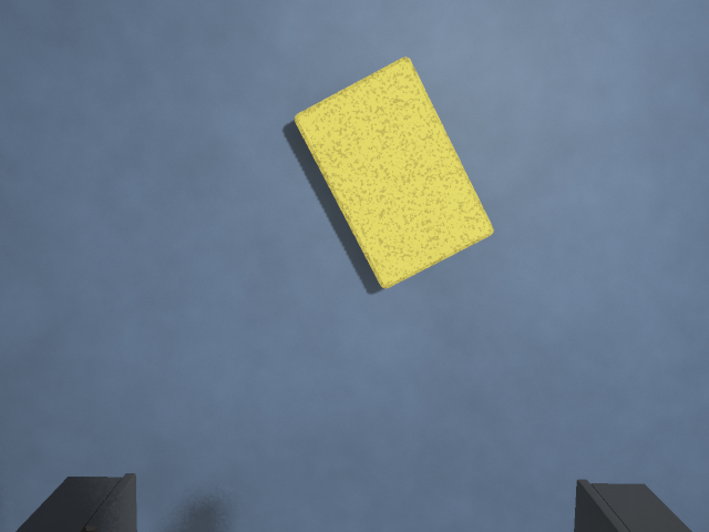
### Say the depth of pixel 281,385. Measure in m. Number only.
0.416

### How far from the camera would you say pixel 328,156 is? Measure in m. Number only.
0.369

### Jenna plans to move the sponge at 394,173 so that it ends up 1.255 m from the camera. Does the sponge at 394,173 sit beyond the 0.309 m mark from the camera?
yes

